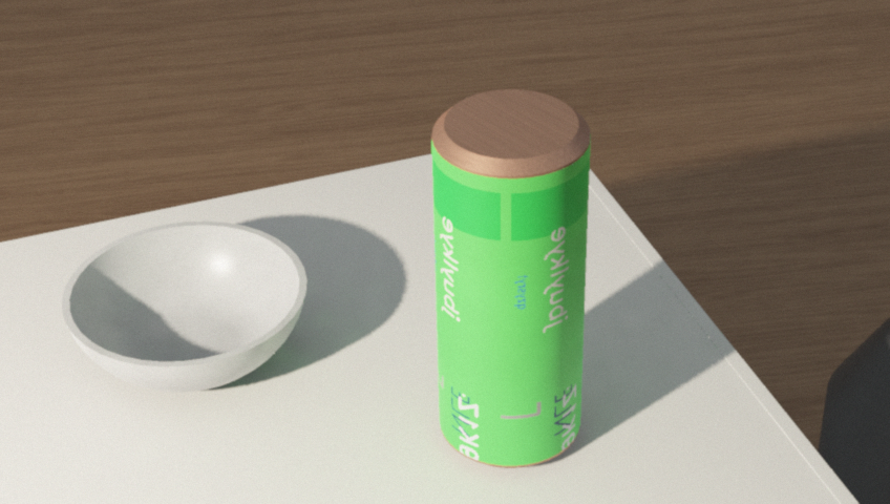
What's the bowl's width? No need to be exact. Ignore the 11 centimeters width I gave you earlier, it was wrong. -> 9 centimeters
